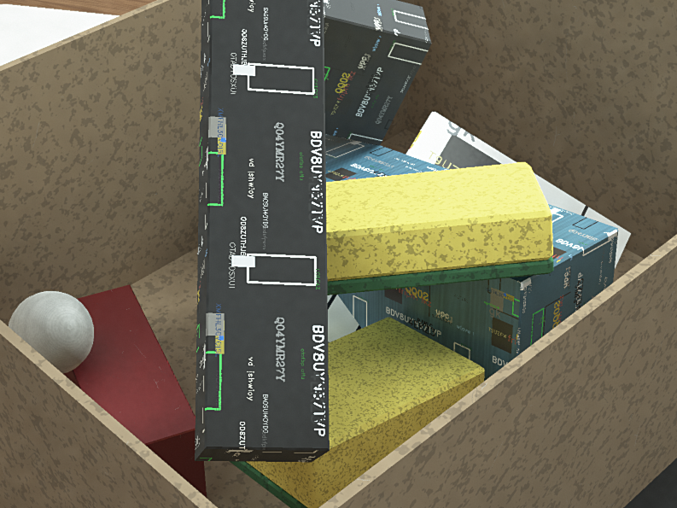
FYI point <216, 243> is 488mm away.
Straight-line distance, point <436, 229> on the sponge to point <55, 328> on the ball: 194mm.
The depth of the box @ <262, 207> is 496mm.
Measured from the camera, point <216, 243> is 488mm away.
